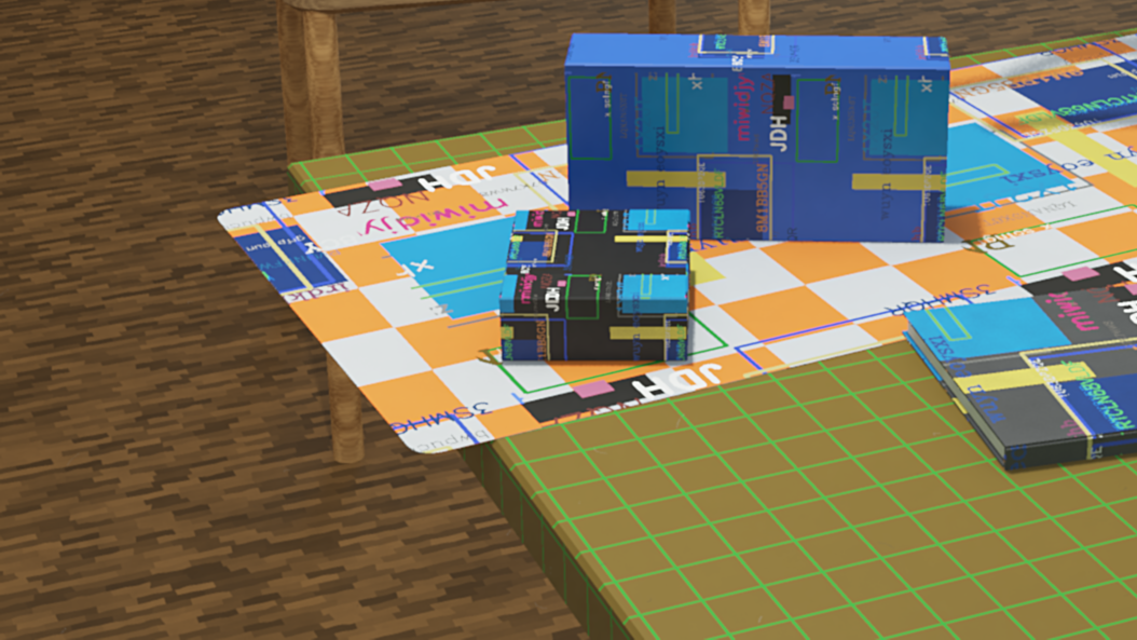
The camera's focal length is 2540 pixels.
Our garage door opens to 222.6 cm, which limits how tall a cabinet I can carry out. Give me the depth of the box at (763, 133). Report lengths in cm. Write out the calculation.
True size ≈ 16.9 cm
Edge pixels: (567, 136), (948, 140)
Size in the image = √((948 − 567)² + (140 − 136)²) = 381 px
Distance from the camera = focal length × true size ÷ size in the image = 2540 × 16.9 ÷ 381 = 112.7 cm
